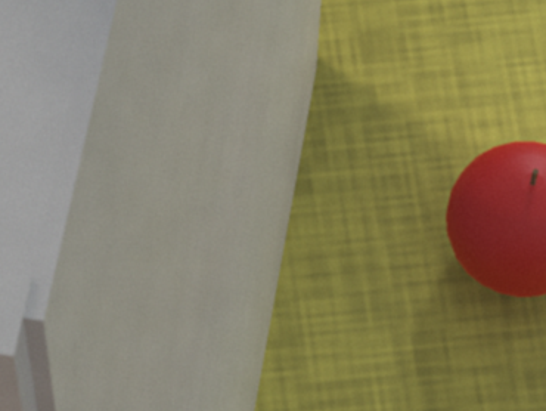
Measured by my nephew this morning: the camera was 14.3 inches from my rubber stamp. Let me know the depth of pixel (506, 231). About 41.9 inches from the camera.
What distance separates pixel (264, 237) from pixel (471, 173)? 5.6 inches
